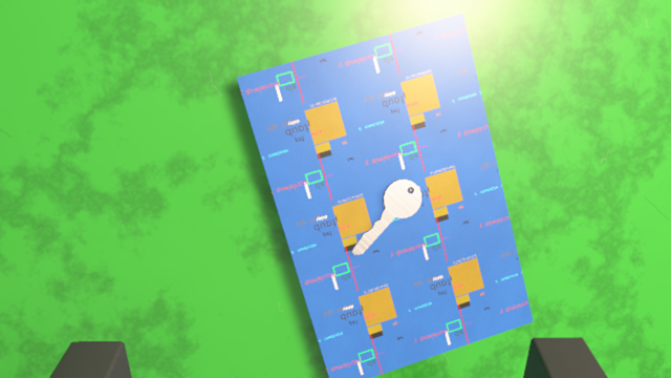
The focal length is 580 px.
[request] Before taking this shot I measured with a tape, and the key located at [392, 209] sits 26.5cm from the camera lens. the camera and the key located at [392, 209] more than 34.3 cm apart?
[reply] no
